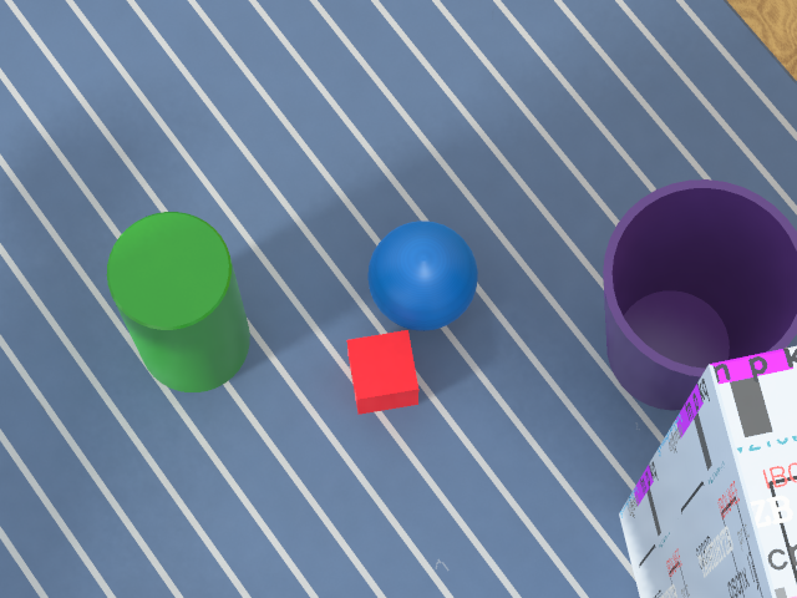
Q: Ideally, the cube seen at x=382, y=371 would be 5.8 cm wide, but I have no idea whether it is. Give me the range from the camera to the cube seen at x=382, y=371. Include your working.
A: True span ≈ 2.2 cm
Endpoints: (353, 377), (414, 366)
Apparent span = √((414 − 353)² + (377 − 366)²) = 62 px
Focal length ≈ 1860 px
Depth = focal length × true span / apparent span = 1860 × 2.2 / 62 = 66.0 cm
